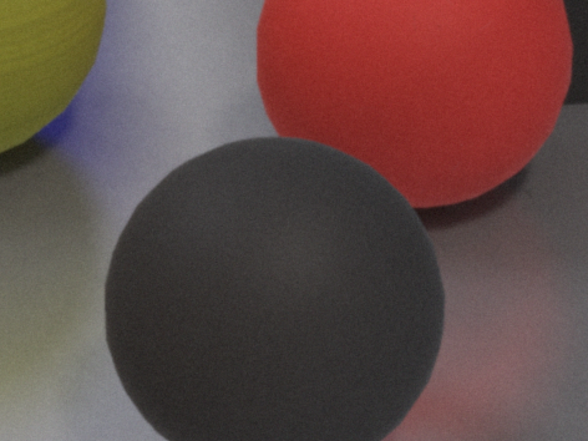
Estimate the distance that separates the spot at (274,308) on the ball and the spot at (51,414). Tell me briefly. I get 68 mm.
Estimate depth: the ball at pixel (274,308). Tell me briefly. The depth is 449 mm.
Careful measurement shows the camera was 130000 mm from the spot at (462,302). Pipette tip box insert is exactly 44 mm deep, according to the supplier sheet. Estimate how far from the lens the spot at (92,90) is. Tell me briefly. About 606 mm from the camera.
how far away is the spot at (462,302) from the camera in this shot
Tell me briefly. 130000 mm can't be right. It looks like about 533 mm.
